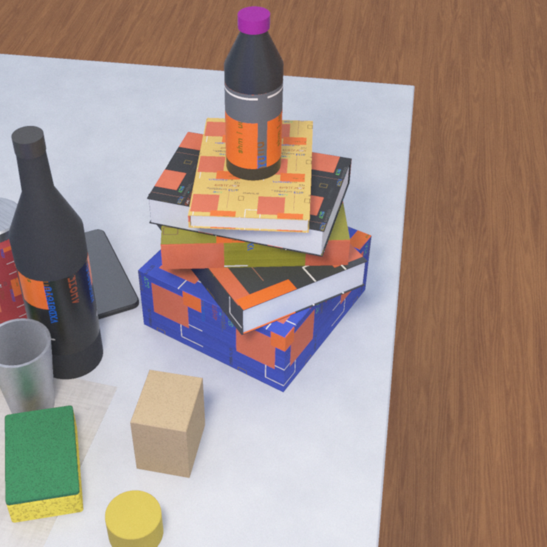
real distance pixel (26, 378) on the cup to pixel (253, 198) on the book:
0.292 m
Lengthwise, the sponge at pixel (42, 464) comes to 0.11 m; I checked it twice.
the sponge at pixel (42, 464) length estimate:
0.11 m
